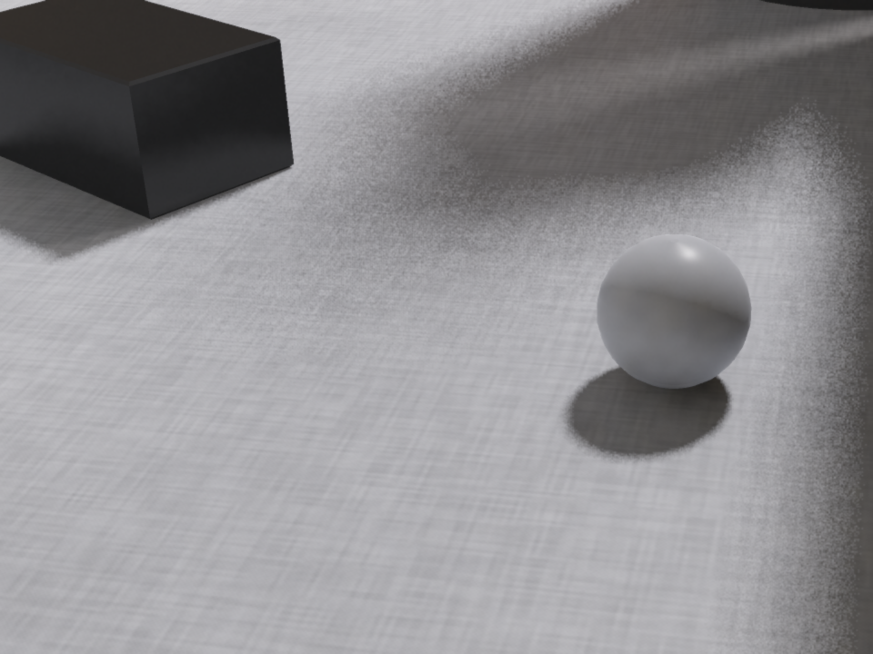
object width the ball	2.5 centimetres.
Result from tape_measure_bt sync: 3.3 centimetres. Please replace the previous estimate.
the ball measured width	3.3 centimetres.
